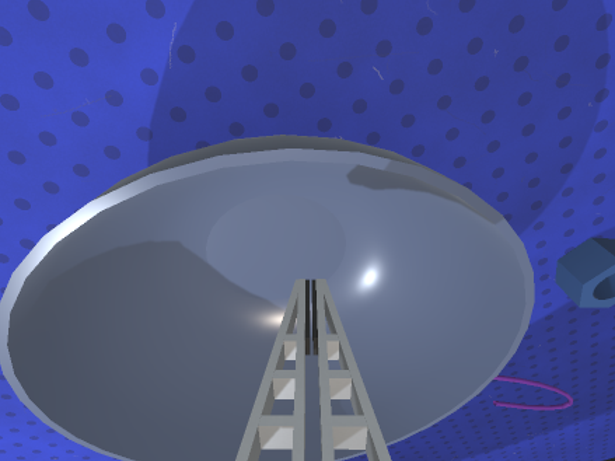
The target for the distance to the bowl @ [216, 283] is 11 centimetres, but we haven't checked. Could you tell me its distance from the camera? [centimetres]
18.5 centimetres
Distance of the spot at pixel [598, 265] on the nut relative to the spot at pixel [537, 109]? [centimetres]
10.9 centimetres
